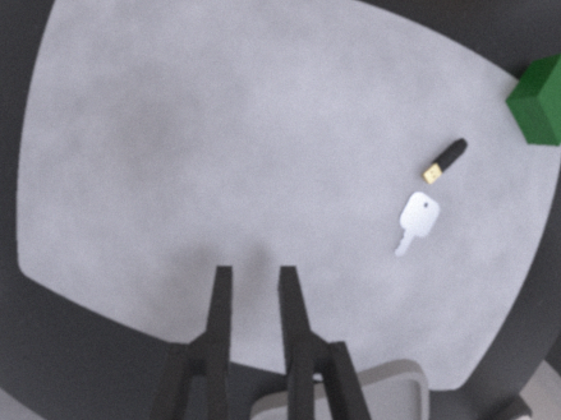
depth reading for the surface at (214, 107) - 17.3 centimetres.
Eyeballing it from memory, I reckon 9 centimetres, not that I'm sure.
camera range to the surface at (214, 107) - 17.3 centimetres.
